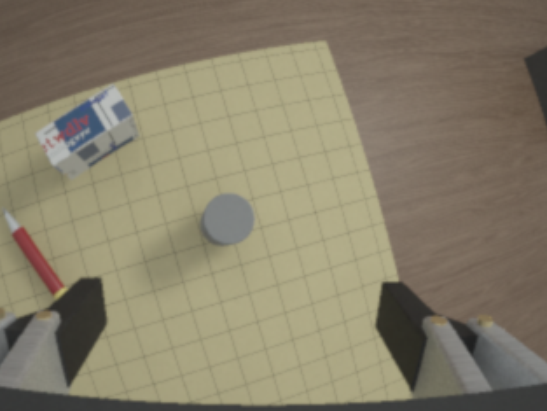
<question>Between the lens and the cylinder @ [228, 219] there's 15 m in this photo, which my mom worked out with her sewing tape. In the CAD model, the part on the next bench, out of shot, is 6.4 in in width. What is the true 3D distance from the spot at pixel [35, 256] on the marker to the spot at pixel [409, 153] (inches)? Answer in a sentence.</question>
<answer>It comes to 51.6 in.</answer>
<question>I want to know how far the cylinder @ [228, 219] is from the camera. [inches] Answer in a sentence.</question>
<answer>I think there's been a mix-up: it looks like 15.3 in, not 15 m.</answer>
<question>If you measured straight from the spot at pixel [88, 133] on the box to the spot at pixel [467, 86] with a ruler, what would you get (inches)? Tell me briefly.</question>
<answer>About 62.7 in.</answer>
